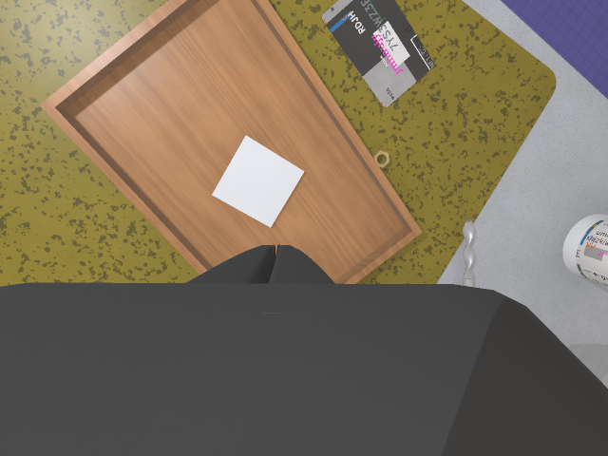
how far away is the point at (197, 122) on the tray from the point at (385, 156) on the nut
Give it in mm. 154 mm
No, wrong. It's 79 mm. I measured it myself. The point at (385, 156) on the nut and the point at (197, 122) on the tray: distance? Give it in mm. 79 mm
